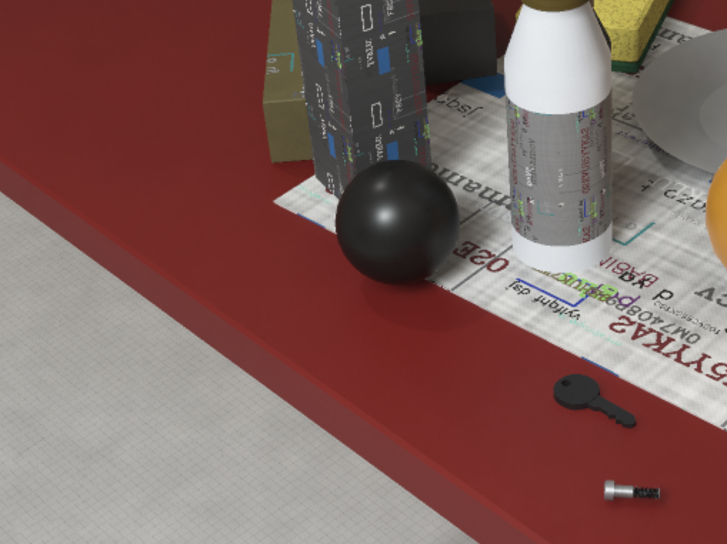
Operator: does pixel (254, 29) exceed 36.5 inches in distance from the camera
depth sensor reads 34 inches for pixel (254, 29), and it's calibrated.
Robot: No
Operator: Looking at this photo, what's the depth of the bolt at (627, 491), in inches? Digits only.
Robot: 22.2
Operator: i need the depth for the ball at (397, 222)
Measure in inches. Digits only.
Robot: 25.2
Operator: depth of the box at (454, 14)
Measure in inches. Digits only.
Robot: 30.6
